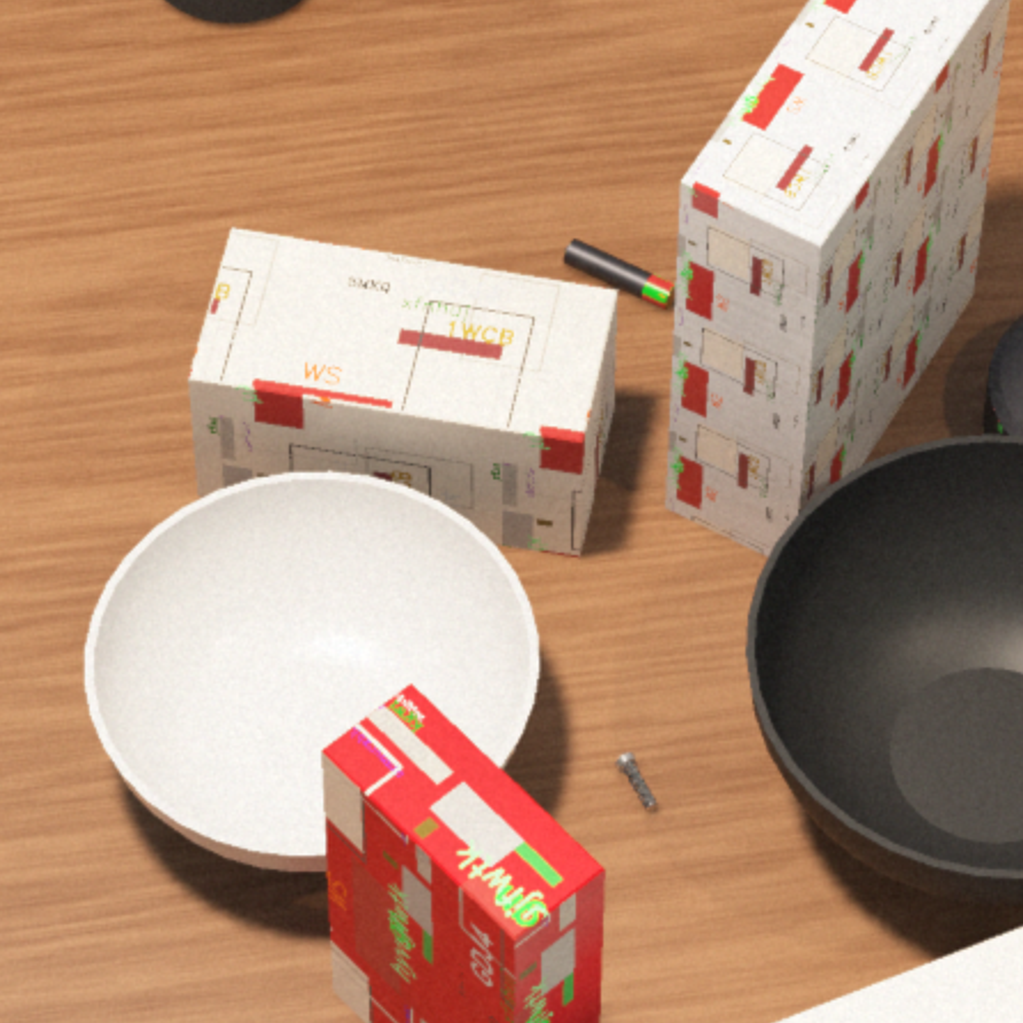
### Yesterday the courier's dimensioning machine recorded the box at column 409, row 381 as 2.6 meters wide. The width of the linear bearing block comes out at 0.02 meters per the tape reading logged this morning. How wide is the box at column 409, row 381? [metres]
That 2.6 meters doesn't fit this picture. I'd estimate 0.08 meters.

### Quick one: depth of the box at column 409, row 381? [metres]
~1.86 meters

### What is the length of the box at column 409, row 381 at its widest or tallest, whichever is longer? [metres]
~0.15 meters

